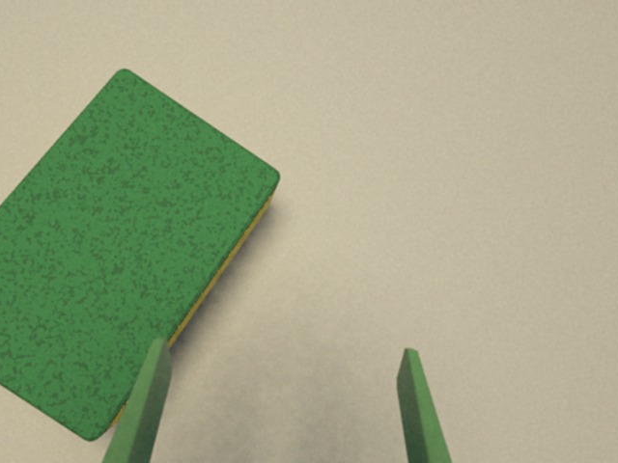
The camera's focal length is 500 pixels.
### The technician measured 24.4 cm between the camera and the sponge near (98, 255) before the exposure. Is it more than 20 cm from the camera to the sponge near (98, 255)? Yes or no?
yes

